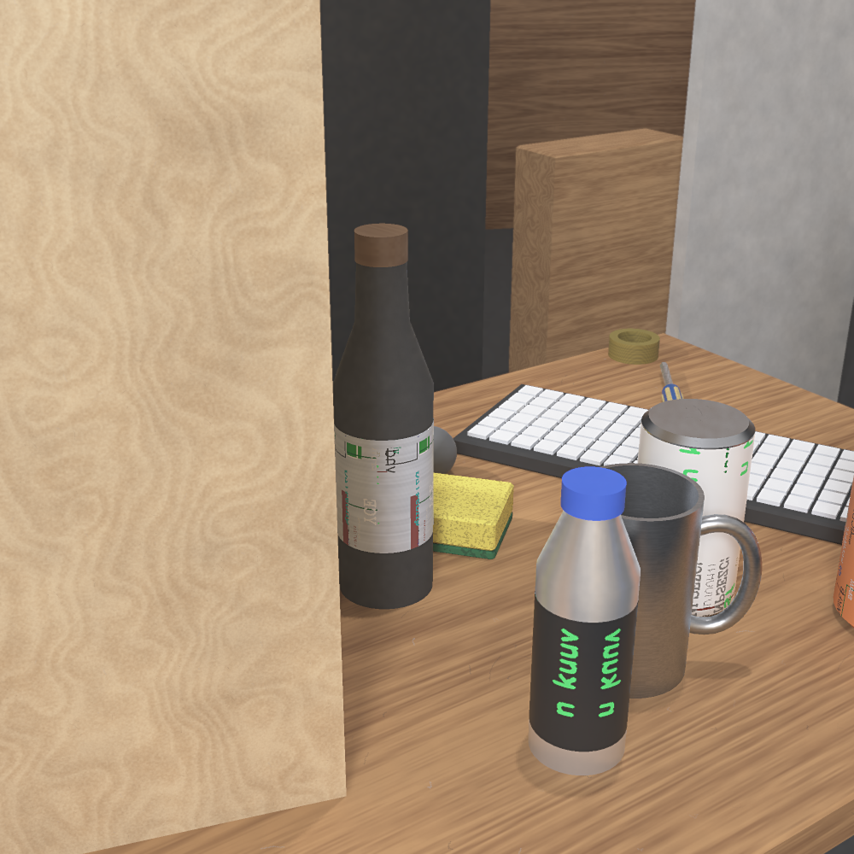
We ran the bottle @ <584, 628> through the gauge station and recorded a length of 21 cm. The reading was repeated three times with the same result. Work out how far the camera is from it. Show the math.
Physical span ≈ 21.0 cm (as stated)
Endpoints: (577, 775), (593, 467)
Span in pixels = √((593 - 577)² + (775 - 467)²) = 308 px
Focal length ≈ 1180 px
Distance = focal length × physical span / span in pixels = 1180 × 21.0 / 308 = 80.5 cm
